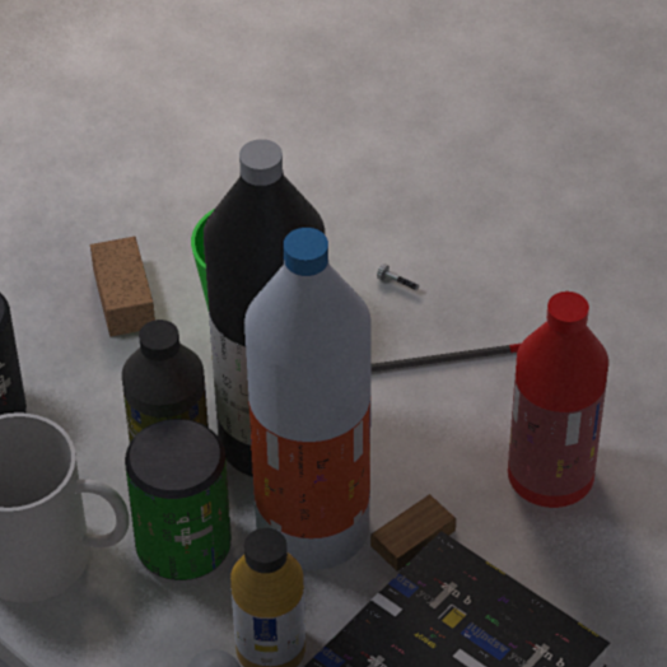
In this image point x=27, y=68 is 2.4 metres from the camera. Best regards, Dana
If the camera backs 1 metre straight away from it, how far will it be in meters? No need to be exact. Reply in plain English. That comes to 3.4 metres.
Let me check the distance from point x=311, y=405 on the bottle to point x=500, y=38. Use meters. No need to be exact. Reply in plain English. The 3D distance between point x=311, y=405 on the bottle and point x=500, y=38 comes to 0.8 metres.
